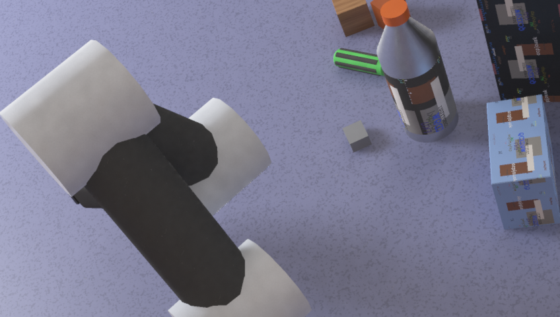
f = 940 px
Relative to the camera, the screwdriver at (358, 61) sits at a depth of 123cm.
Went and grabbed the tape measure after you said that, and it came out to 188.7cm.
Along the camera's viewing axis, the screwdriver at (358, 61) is 188.7cm out.
